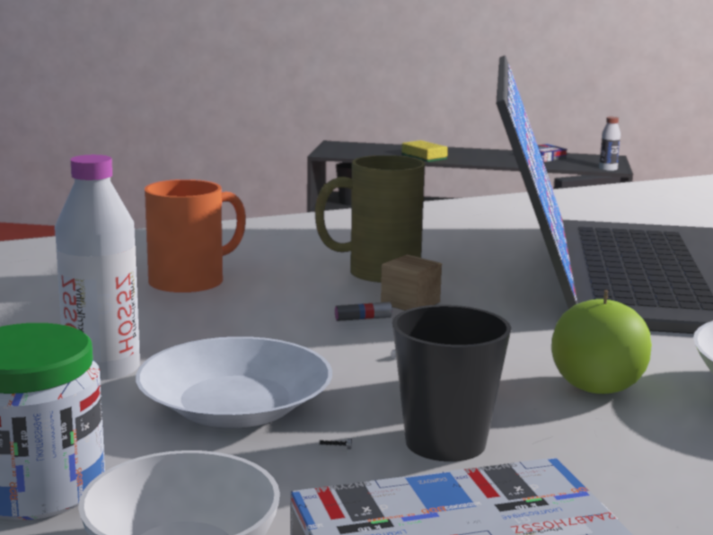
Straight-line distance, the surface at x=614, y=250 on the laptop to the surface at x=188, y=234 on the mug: 17.8 inches.
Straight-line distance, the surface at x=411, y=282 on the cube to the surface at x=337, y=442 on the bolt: 11 inches.
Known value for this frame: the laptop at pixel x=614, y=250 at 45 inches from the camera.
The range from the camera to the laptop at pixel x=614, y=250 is 45 inches.
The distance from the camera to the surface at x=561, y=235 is 43.2 inches.
